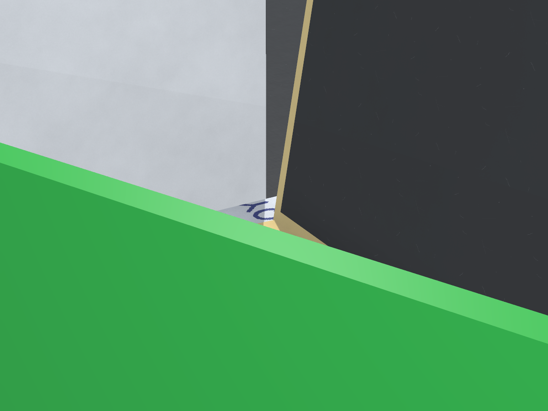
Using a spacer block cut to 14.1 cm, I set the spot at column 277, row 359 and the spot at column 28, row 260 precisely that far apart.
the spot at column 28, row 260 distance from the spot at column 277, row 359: 14.1 cm
